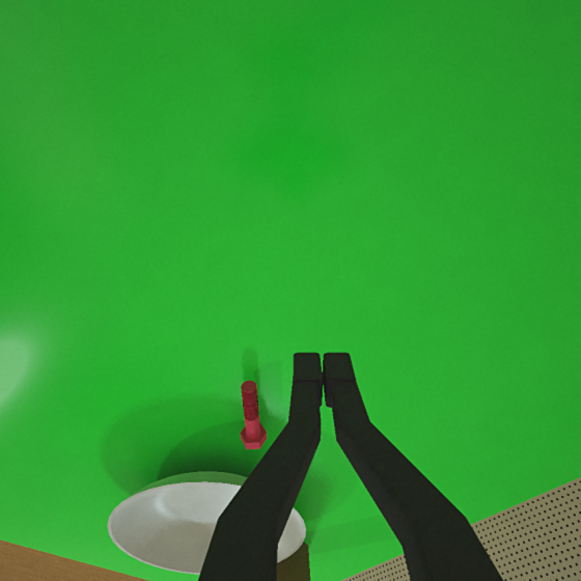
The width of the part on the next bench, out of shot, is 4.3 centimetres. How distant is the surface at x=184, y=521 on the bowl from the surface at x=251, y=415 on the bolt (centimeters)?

It comes to 20.1 centimetres.

